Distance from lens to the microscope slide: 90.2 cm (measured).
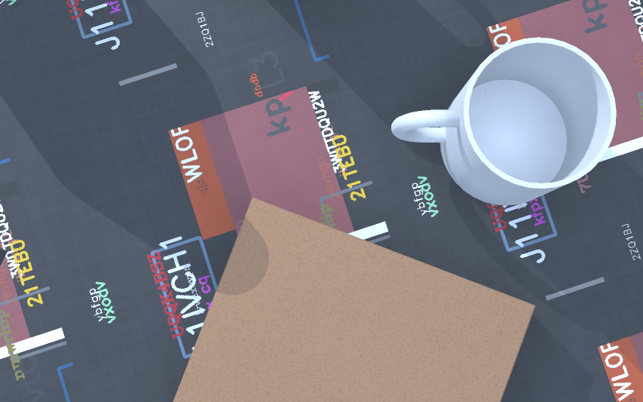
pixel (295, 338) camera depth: 70.7 cm
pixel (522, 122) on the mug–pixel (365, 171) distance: 10.8 cm
